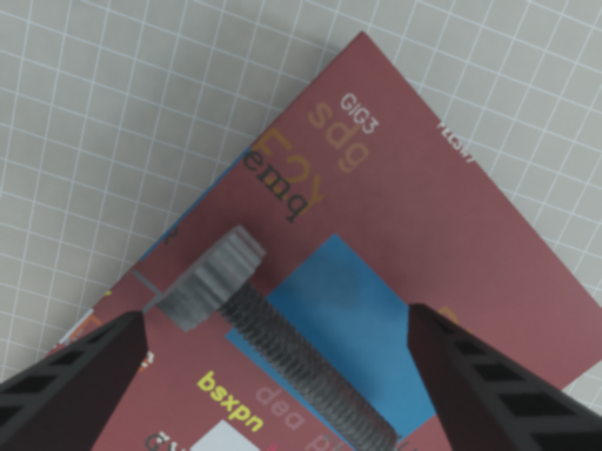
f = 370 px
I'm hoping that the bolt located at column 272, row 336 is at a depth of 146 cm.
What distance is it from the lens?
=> 9 cm.
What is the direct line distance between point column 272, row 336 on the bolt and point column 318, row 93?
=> 6 cm.
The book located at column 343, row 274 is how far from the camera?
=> 11 cm.
